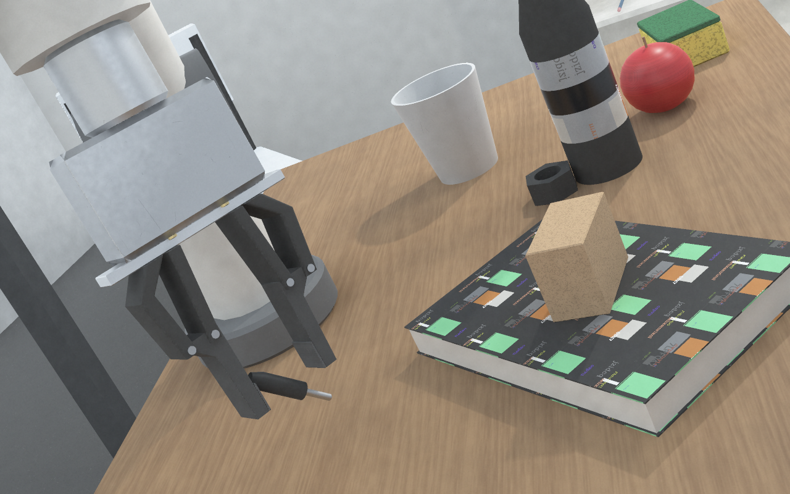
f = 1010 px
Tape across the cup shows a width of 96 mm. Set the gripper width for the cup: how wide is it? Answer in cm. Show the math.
Physical size = 9.6 cm (from the question)
No estimate is needed, so the answer is 9.6 cm.
